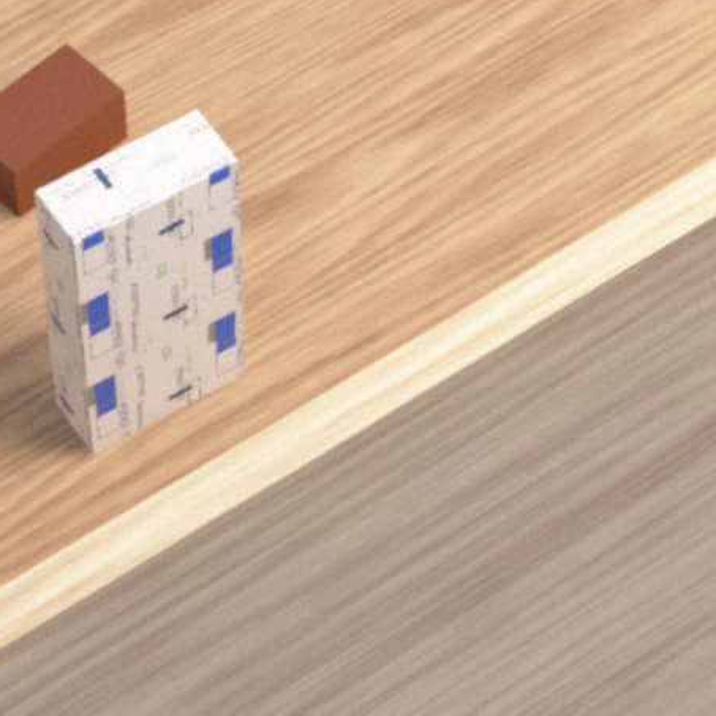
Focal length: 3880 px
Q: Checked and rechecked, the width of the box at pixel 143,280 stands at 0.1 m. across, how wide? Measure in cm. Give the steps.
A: Real size = 10.0 cm (as stated)
No estimate is needed, so the answer is 10.0 cm.
